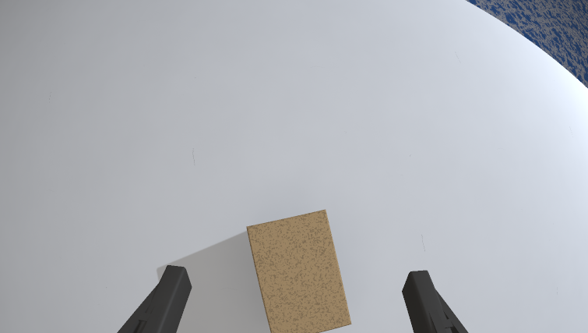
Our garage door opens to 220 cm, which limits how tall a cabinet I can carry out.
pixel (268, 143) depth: 20.2 cm
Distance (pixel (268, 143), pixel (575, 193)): 32.4 cm
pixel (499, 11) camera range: 147.5 cm
